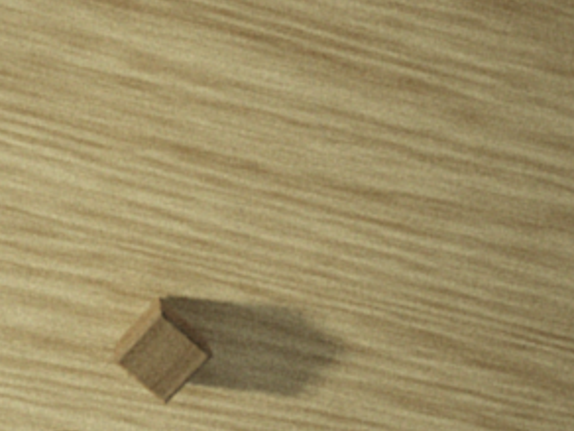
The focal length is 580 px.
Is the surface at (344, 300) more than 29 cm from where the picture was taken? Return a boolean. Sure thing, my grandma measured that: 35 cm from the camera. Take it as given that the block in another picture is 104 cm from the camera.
true
